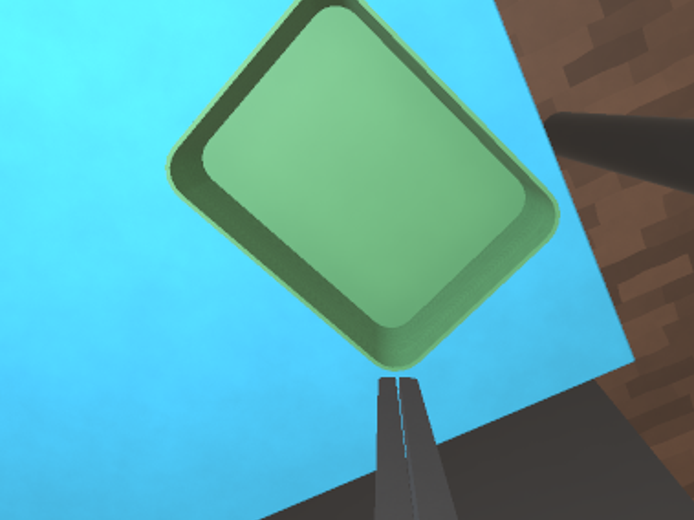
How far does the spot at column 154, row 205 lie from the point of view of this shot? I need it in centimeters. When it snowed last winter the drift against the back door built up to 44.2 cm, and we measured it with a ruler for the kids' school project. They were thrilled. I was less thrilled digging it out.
about 49.9 cm
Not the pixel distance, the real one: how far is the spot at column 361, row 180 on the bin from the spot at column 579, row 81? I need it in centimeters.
about 79 cm
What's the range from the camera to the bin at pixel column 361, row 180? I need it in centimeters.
about 48.1 cm
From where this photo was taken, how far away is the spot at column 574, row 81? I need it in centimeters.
about 105.2 cm
